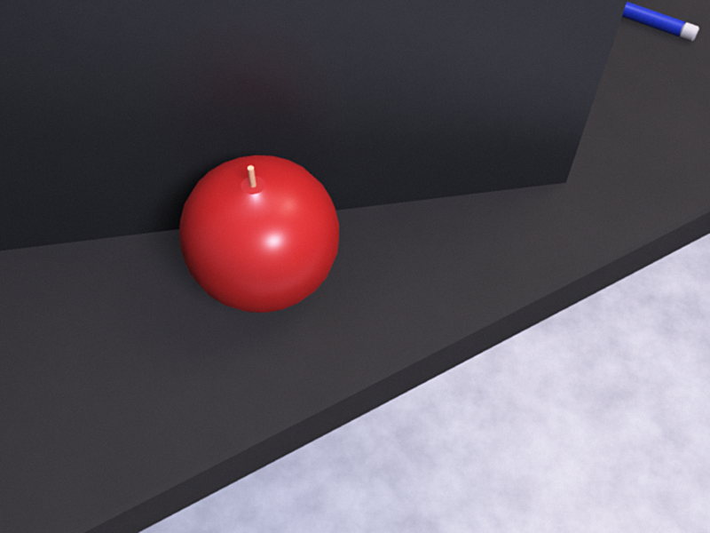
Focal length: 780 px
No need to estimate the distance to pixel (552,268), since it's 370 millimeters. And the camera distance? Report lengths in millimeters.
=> 370 millimeters
